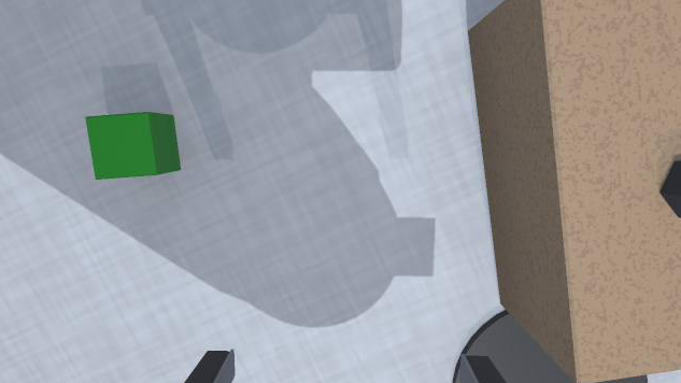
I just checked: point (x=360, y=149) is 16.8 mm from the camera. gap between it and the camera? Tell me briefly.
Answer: It looks closer to 16.8 cm, so I'd double-check that 16.8 mm.
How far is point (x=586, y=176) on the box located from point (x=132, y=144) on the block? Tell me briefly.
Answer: roughly 14.9 cm
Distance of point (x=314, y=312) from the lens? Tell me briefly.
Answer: The depth is 17.8 cm.
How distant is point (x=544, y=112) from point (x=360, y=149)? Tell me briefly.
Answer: About 7.5 cm, straight-line.
